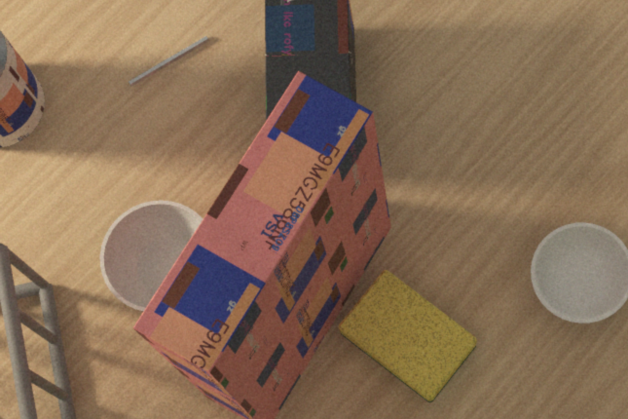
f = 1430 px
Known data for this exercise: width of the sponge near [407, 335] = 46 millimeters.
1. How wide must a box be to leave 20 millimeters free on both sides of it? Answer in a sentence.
It works out to 86 millimeters.
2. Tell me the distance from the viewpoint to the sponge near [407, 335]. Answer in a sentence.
The camera is 821 millimeters from the sponge near [407, 335].
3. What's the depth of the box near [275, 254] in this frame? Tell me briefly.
Depth: 646 millimeters.
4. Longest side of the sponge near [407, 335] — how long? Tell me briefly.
69 millimeters end to end.
